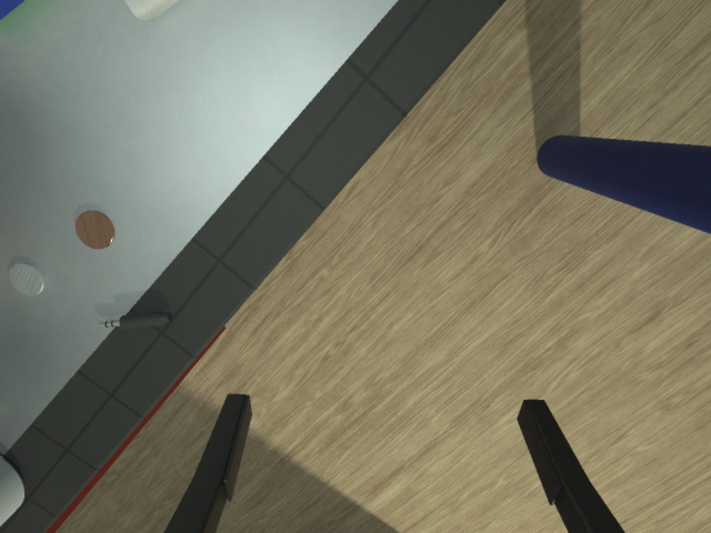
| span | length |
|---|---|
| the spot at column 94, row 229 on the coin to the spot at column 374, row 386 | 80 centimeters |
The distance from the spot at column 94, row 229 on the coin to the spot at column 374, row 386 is 80 centimeters.
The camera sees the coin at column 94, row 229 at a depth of 16.6 centimeters.
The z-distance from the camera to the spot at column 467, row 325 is 84.4 centimeters.
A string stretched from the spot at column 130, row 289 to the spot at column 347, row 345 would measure 72.8 centimeters.
